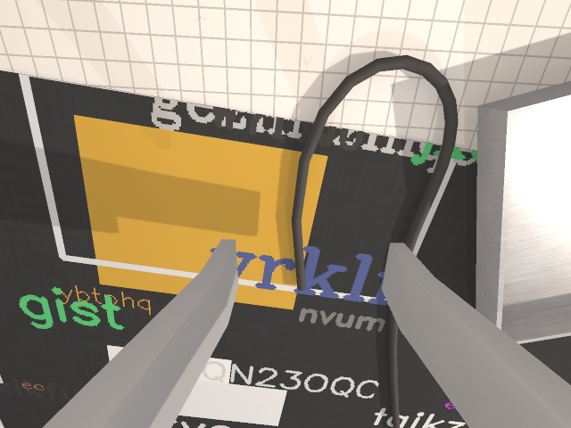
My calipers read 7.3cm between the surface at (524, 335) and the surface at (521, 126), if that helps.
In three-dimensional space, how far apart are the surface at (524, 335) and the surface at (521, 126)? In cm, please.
7.3cm

